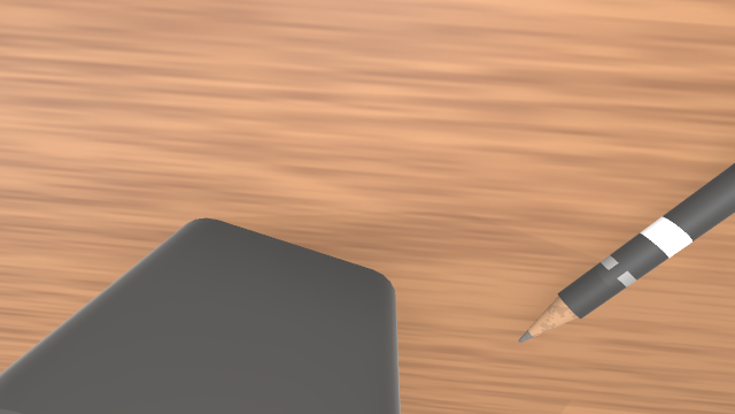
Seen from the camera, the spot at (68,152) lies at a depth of 11.8 cm.
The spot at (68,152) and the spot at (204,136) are 4.8 cm apart.
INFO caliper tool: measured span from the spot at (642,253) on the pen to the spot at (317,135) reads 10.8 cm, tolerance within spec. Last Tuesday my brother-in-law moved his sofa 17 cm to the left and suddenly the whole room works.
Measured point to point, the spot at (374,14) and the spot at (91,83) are 8.9 cm apart.
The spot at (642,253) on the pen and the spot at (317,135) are 10.8 cm apart.
